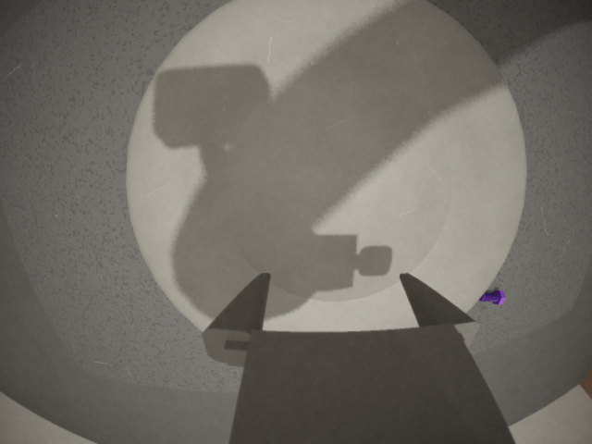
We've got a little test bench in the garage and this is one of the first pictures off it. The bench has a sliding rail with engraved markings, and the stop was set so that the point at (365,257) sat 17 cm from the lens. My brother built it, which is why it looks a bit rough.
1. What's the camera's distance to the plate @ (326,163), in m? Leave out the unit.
0.15
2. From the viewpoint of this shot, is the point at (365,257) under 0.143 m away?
no
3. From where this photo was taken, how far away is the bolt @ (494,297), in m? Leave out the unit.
0.18
